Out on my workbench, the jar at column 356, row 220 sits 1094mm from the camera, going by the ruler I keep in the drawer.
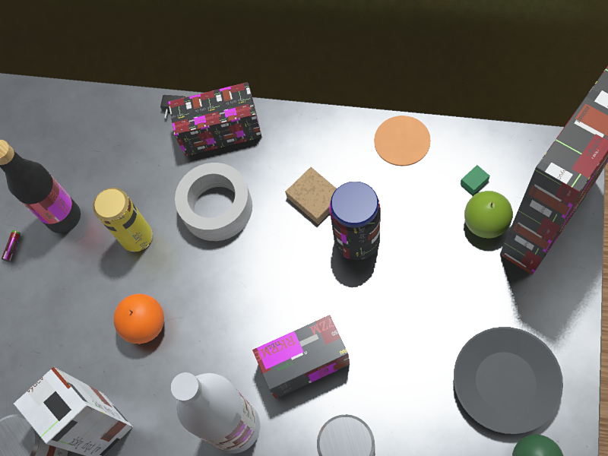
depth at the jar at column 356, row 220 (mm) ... 1094
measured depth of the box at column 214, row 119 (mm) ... 1265
